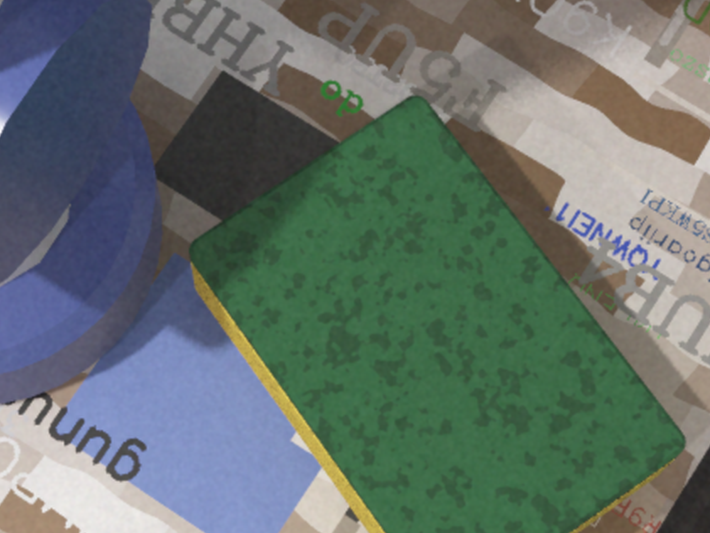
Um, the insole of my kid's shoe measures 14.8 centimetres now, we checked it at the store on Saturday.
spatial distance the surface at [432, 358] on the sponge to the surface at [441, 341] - 0.4 centimetres
